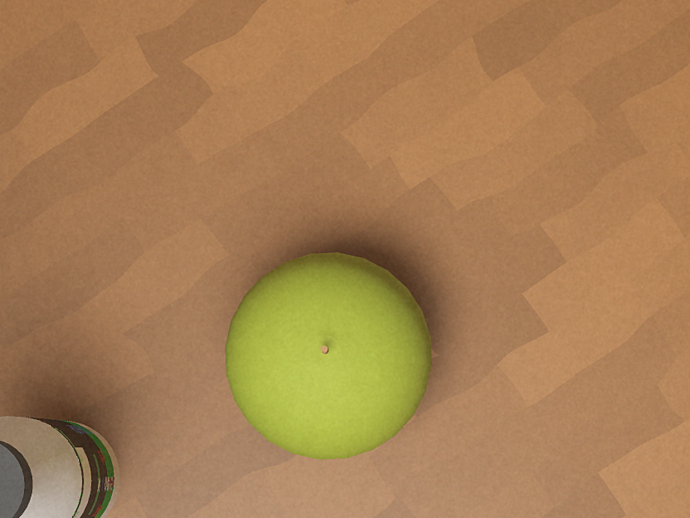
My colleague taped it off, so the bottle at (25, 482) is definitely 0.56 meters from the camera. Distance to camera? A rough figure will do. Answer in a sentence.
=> It's 0.56 meters away.
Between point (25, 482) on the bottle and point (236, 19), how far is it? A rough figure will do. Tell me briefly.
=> 0.24 meters
